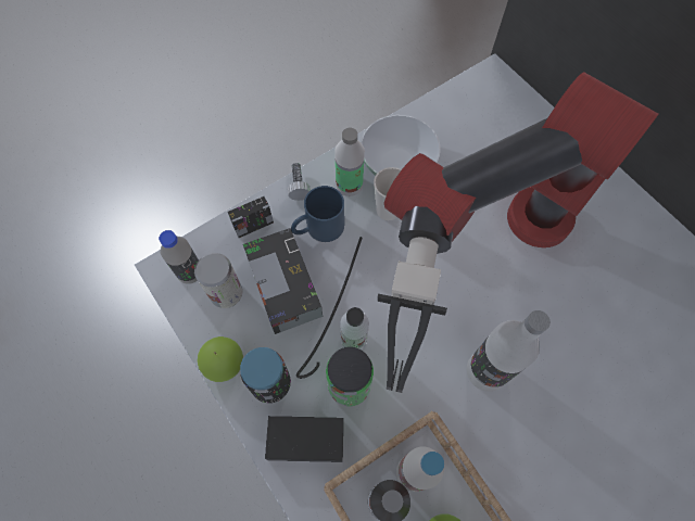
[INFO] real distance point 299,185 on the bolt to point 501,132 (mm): 484
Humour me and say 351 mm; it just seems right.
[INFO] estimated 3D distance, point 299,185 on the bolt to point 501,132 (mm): 484
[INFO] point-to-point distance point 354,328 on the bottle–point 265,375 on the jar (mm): 166
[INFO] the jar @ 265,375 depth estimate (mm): 887
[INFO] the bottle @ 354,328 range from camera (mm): 924
